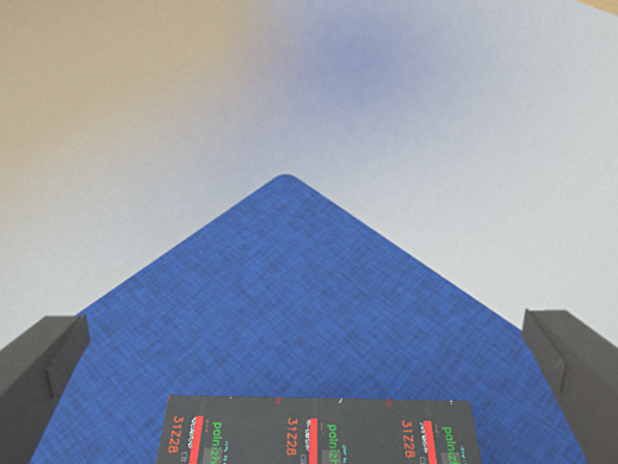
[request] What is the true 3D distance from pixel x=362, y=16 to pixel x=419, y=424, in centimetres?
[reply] about 60.5 cm
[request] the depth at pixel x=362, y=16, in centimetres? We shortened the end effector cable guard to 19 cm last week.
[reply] about 75.2 cm
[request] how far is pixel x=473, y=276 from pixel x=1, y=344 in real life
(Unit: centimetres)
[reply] about 38 cm
